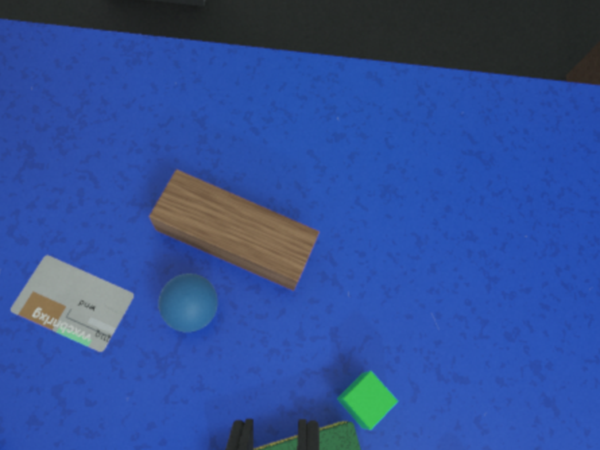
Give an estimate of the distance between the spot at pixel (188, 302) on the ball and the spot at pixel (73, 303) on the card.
About 111 mm.
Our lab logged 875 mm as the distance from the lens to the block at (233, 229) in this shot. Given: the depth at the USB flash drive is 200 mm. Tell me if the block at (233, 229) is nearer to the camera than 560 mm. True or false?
False.
